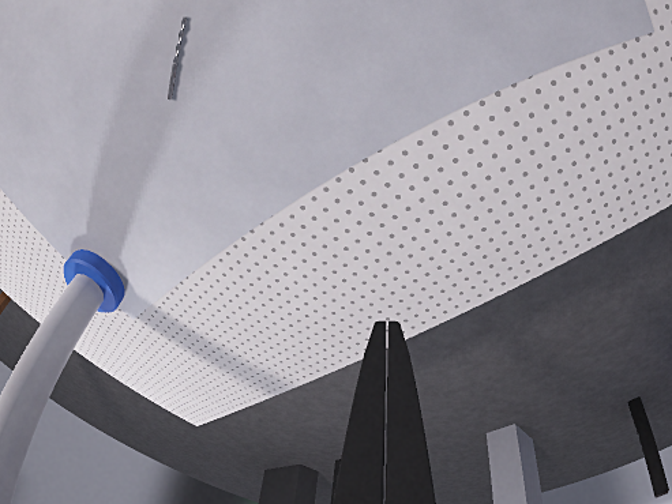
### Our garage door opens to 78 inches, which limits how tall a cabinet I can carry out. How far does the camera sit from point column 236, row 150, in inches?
~10.6 inches

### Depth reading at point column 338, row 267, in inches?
~13 inches

